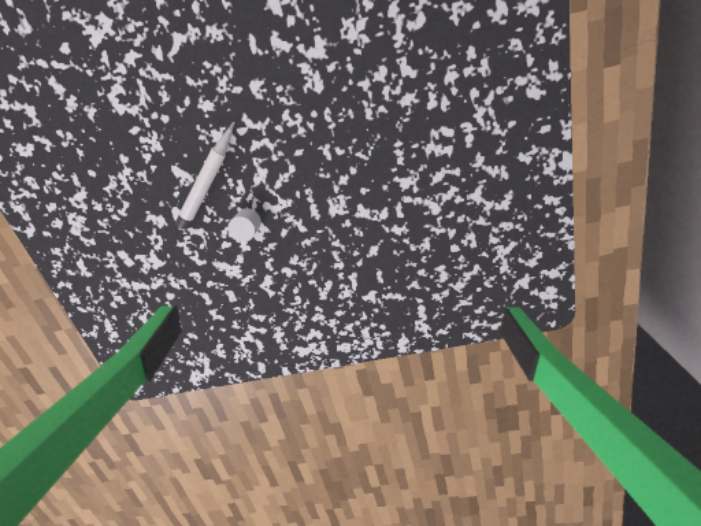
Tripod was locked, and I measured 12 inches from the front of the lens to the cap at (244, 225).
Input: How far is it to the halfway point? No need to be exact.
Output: 6 inches
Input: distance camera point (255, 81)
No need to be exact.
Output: 11 inches
